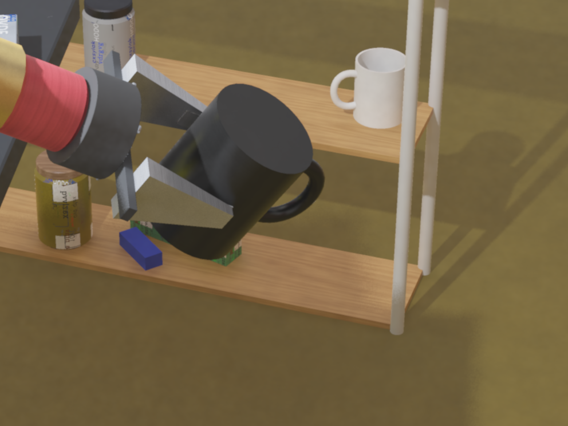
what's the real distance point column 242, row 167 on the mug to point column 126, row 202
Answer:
0.074 metres
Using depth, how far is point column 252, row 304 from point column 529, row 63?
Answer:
0.899 metres
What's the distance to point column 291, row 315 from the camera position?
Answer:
2.839 metres
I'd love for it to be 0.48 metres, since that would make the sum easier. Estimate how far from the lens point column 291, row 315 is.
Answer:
2.839 metres
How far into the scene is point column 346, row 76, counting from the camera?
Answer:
2.695 metres
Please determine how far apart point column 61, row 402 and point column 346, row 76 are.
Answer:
0.598 metres
